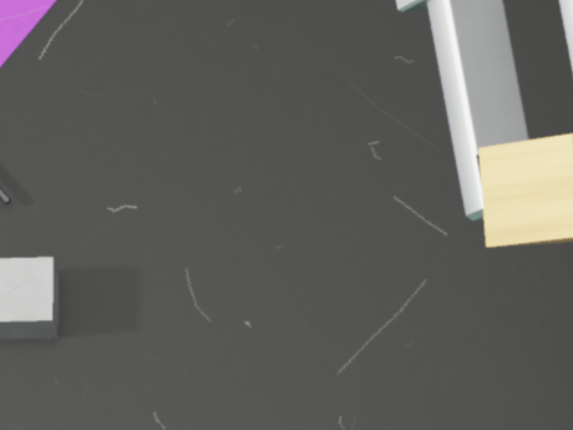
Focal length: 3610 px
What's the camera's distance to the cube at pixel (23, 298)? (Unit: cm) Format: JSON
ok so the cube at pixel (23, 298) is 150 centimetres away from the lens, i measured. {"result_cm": 150}
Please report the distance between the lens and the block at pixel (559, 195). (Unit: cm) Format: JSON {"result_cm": 113.1}
